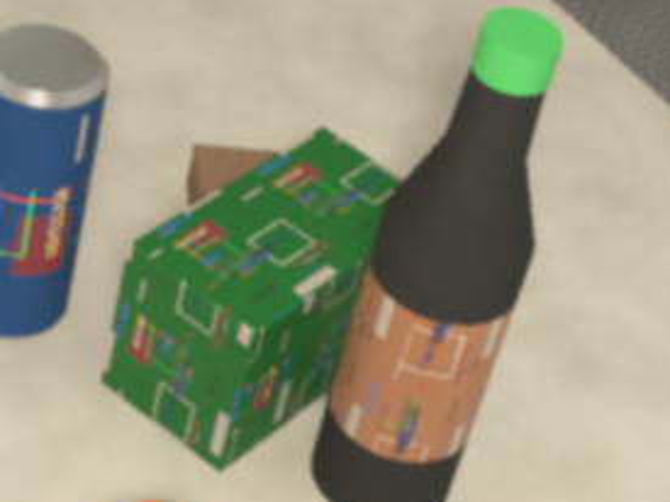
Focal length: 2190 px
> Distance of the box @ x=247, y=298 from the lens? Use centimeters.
87
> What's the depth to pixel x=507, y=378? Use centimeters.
98
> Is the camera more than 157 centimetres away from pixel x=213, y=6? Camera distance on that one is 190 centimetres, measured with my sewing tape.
yes
